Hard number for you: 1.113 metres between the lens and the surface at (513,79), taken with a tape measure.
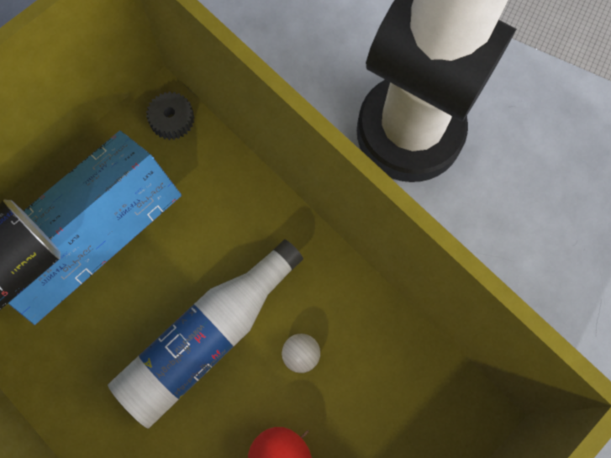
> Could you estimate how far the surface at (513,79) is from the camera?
The range from the camera to the surface at (513,79) is 1.113 metres.
